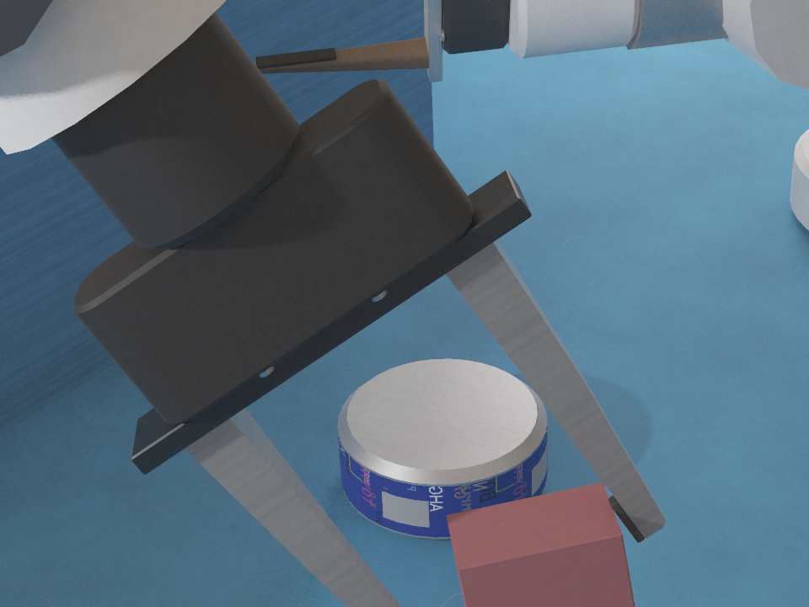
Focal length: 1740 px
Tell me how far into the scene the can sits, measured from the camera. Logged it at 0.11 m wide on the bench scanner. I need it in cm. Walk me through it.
Physical span ≈ 11.0 cm, as given
Edges: (339, 449), (547, 449)
Apparent span = 547 − 339 = 208 px
Distance = focal length × physical span ÷ apparent span = 1740 × 11.0 ÷ 208 = 92.0 cm
